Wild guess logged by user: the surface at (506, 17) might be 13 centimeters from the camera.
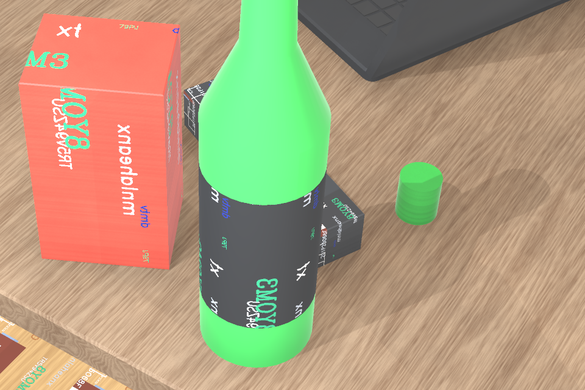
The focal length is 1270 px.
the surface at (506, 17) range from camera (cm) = 108.8
